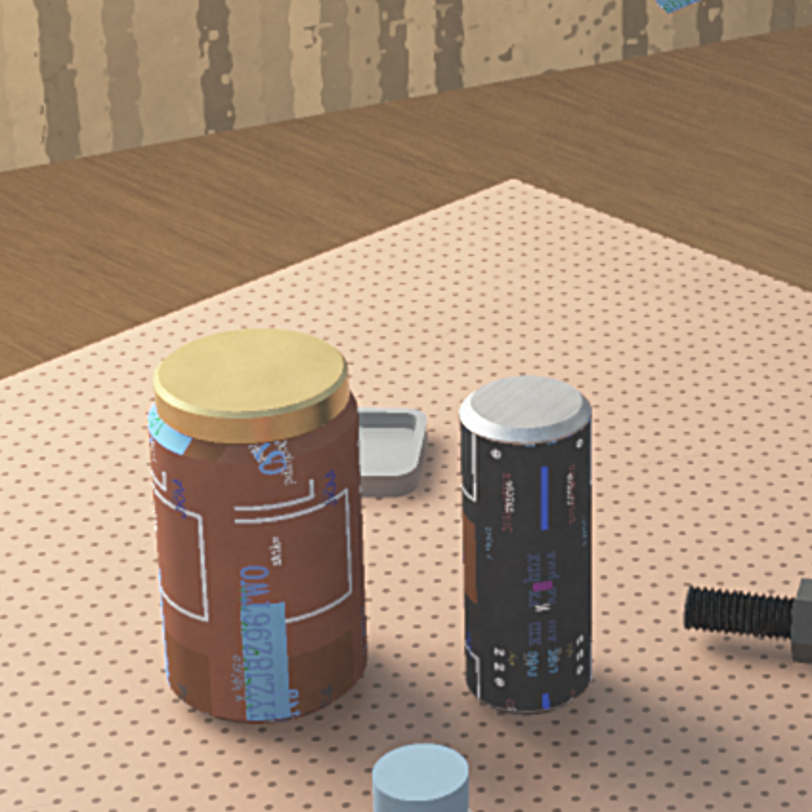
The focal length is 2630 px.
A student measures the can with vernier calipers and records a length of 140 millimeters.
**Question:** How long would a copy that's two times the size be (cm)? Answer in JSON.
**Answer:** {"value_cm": 28}

